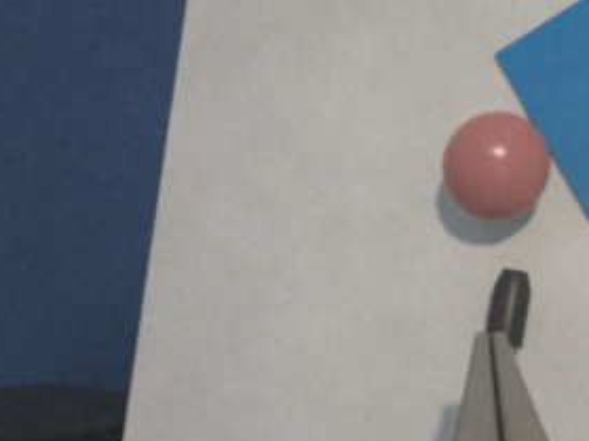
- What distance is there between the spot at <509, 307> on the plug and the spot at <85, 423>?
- Between the spot at <509, 307> on the plug and the spot at <85, 423>, the distance is 43.8 inches.
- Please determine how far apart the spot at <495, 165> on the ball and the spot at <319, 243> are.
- Going straight from the spot at <495, 165> on the ball to the spot at <319, 243> covers 3.8 inches.
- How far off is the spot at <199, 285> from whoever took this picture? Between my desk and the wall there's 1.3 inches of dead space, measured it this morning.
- The distance between the lens and the spot at <199, 285> is 10.3 inches.
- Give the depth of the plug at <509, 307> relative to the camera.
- The distance from the camera to the plug at <509, 307> is 6.3 inches.
